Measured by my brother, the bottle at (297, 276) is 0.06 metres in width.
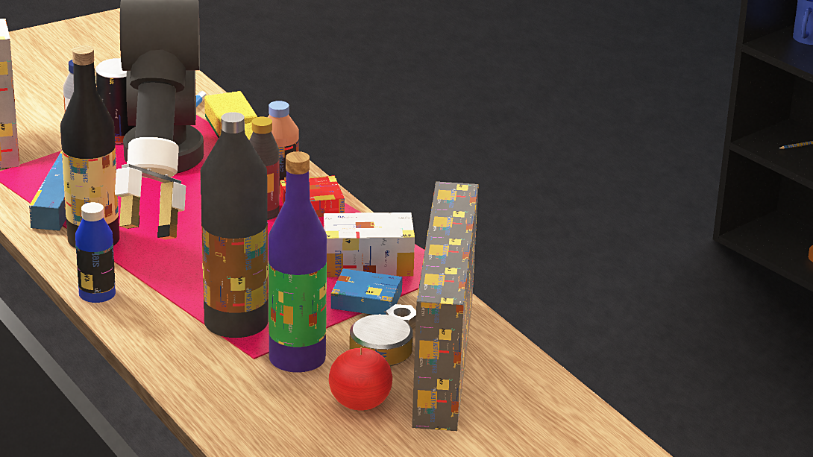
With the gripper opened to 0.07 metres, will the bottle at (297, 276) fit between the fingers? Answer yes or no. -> yes
